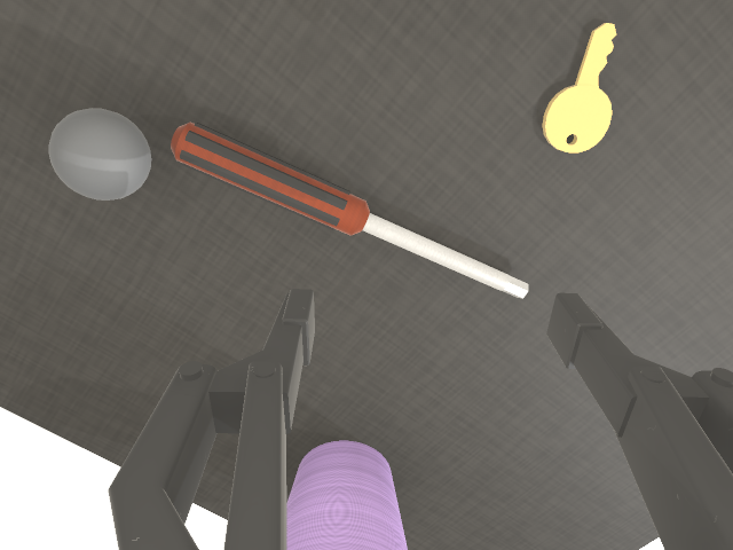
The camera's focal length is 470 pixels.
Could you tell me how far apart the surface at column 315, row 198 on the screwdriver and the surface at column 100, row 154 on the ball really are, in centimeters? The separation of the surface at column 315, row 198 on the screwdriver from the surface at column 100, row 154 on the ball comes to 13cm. 13cm
